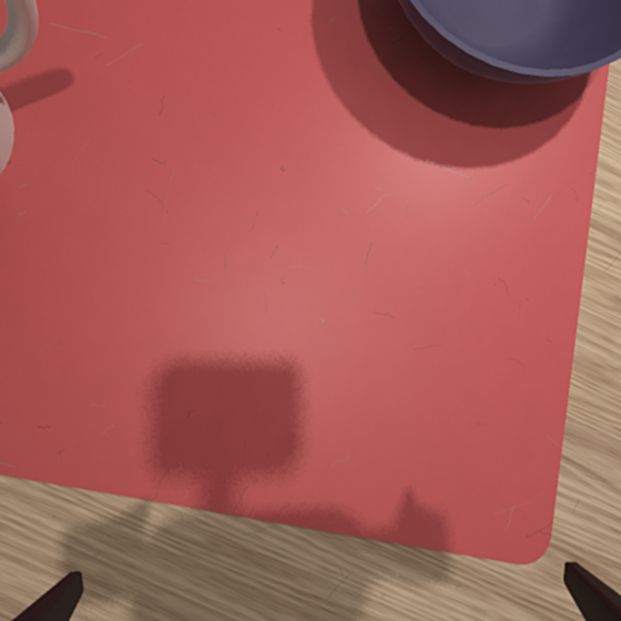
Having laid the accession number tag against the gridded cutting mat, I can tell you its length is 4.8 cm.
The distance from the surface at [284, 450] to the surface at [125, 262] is 10.9 cm.
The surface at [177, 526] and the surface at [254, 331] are 8.9 cm apart.
